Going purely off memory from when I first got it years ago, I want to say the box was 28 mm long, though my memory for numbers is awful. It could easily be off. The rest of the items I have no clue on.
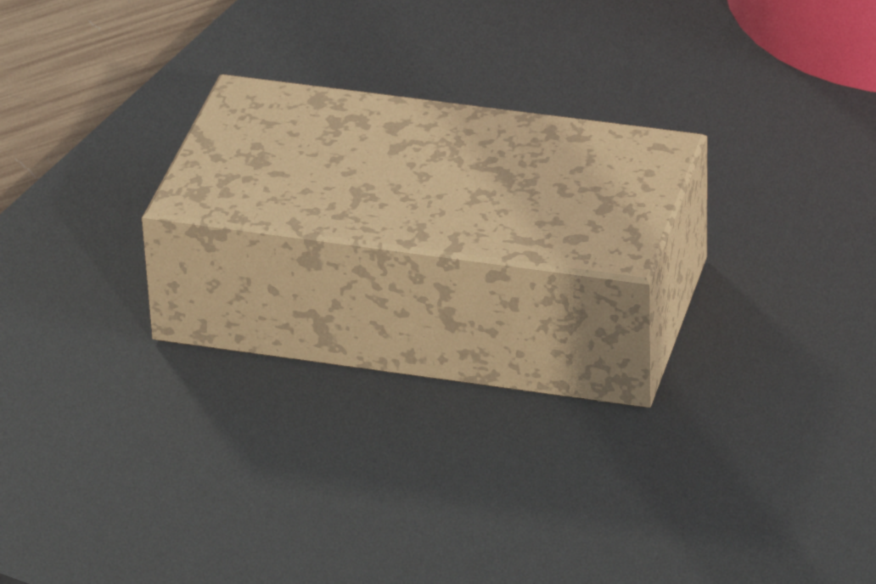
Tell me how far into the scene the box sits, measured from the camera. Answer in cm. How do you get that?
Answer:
True size: about 10.1 cm
Edge pixels: (149, 205), (699, 274)
Apparent size = sqrt((699 - 149)^2 + (274 - 205)^2) = 554 px
Focal length: about 4630 px
Depth = focal length * true size / apparent size = 4630 * 10.1 / 554 = 84.4 cm
